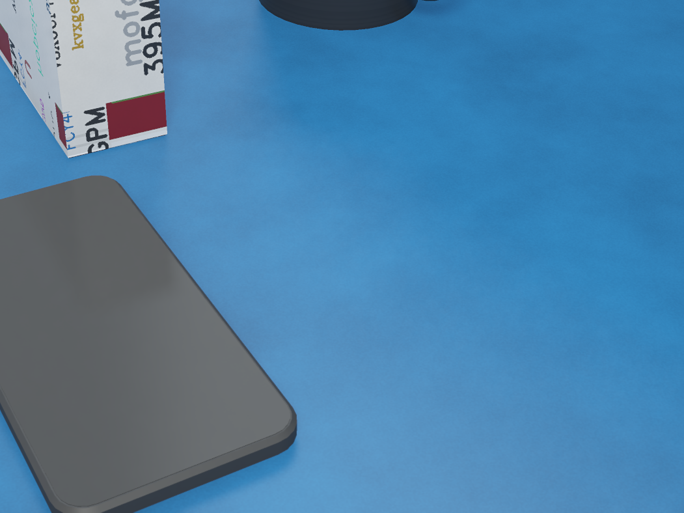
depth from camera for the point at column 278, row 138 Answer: 47.8 centimeters
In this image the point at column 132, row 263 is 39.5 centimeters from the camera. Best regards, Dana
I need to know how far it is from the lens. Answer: 39.5 centimeters
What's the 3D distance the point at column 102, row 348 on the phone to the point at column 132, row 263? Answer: 4.3 centimeters
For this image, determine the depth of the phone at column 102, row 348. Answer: 36.1 centimeters
